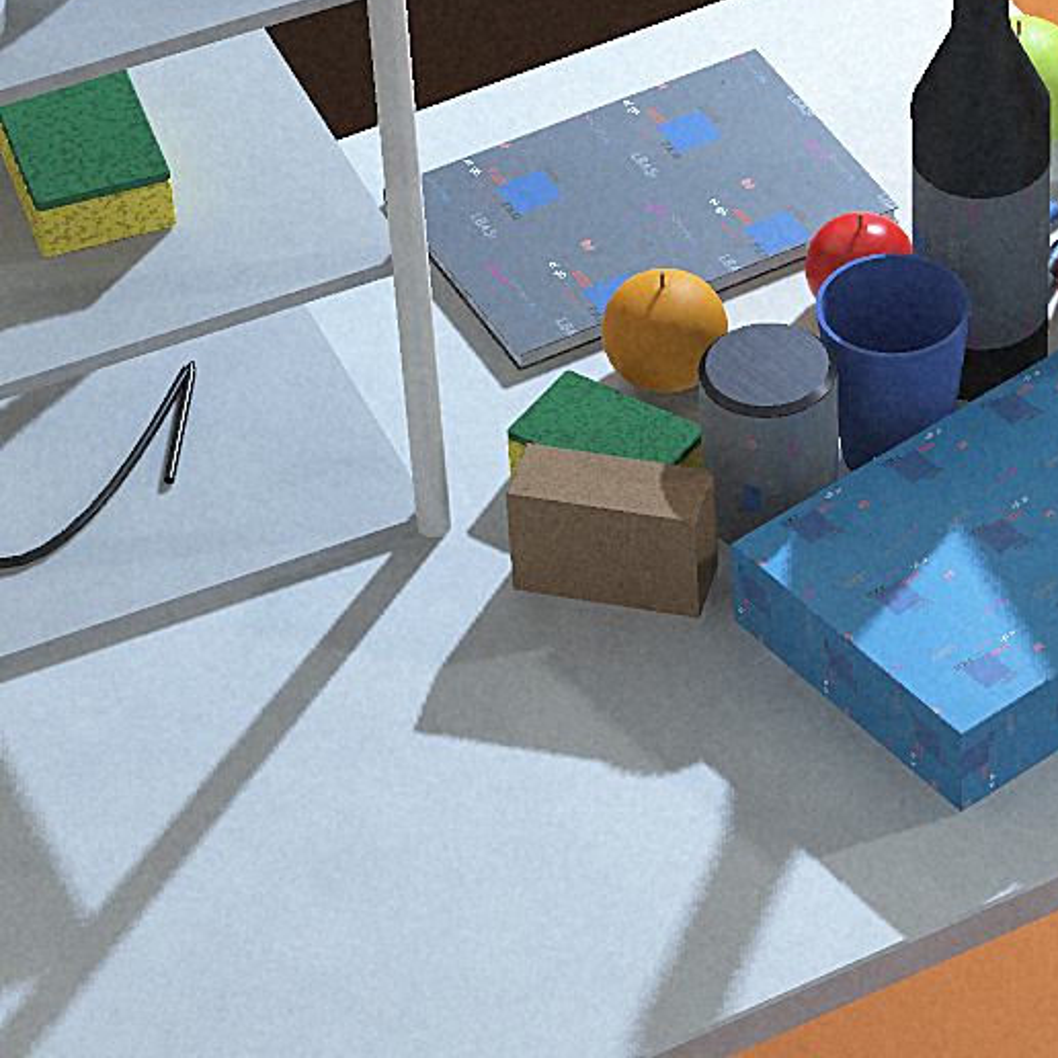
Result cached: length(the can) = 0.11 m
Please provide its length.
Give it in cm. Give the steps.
Real size: about 11.0 cm (as stated)
No estimate is needed, so the answer is 11.0 cm.
